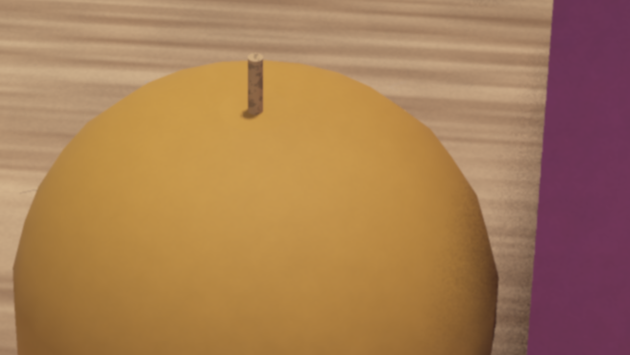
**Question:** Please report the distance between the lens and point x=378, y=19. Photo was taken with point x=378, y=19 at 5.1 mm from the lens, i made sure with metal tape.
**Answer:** That 5.1 mm doesn't fit this picture. I'd estimate 610 mm.

